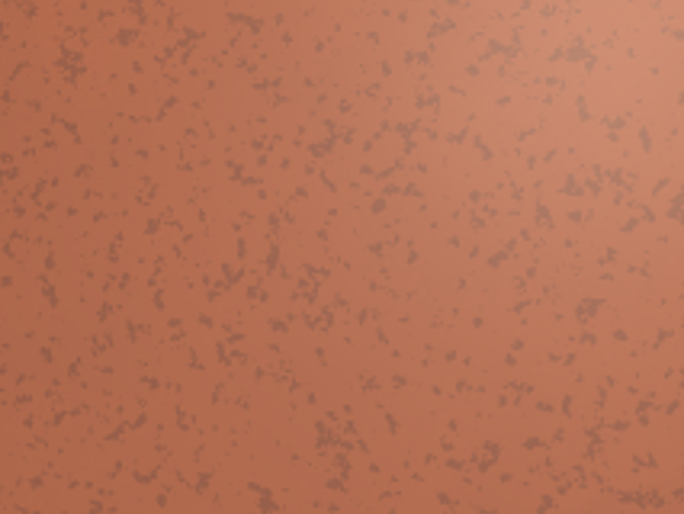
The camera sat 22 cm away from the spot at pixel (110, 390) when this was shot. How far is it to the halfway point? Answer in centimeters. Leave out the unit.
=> 11
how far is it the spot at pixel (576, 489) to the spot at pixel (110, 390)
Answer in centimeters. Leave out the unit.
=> 10
